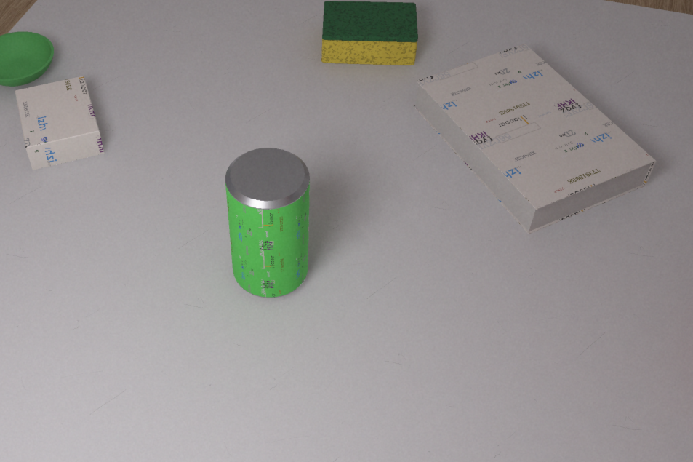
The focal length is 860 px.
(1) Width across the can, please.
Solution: 0.064 metres
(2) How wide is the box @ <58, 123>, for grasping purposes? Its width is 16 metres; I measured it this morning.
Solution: That 16 metres doesn't fit this picture. I'd estimate 0.071 metres.
